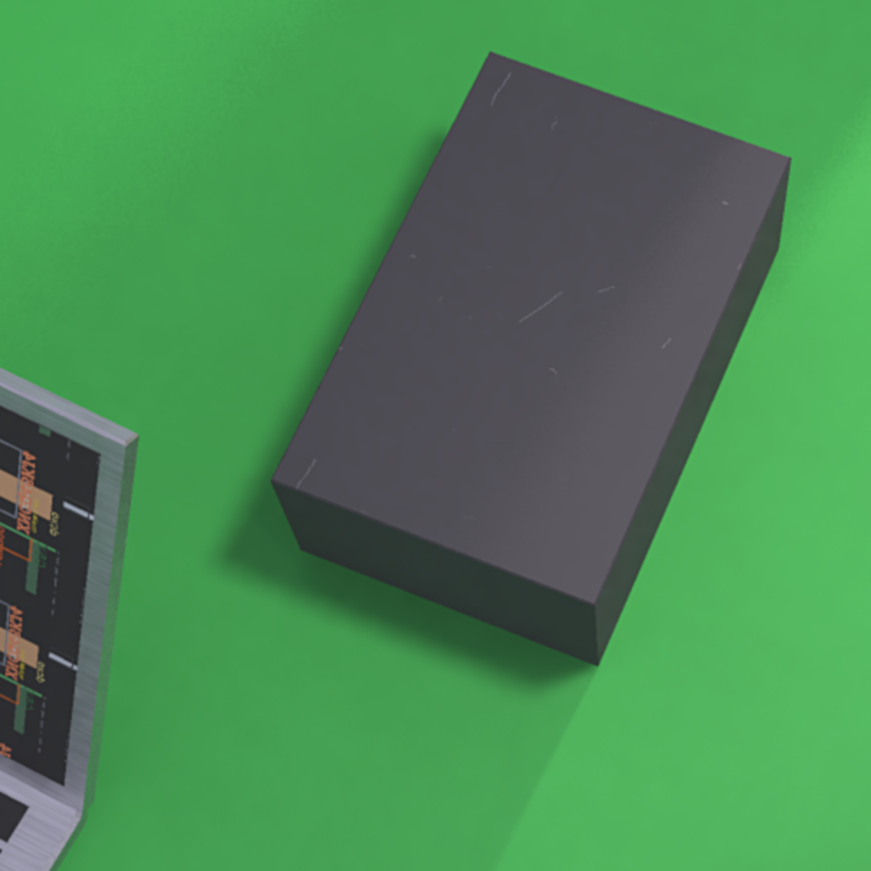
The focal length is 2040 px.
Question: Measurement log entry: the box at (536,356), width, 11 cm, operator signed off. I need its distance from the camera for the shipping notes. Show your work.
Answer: Actual size ≈ 11.0 cm (given)
Endpoints: (373, 279), (703, 421)
Size in the image = √((703 − 373)² + (421 − 279)²) = 359 px
Distance = focal length × actual size ÷ size in the image = 2040 × 11.0 ÷ 359 = 62.5 cm
